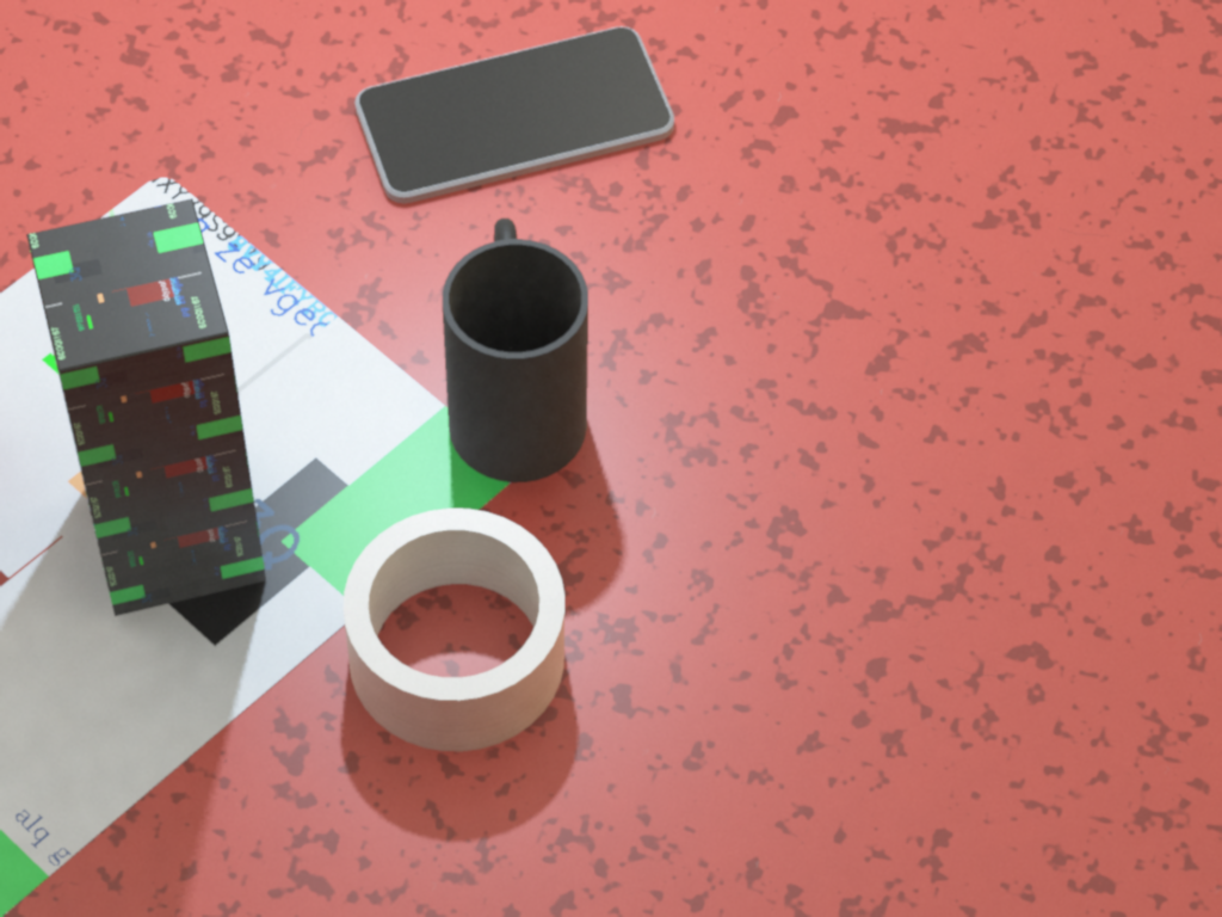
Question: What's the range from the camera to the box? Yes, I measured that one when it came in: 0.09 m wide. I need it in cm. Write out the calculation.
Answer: Actual size = 9.0 cm (from the question)
Opposite edges: (71, 425), (236, 387)
Apparent size = √((236 - 71)² + (425 - 387)²) = 169 px
Focal length ≈ 3250 px
Depth = focal length × actual size / apparent size = 3250 × 9.0 / 169 = 173.1 cm
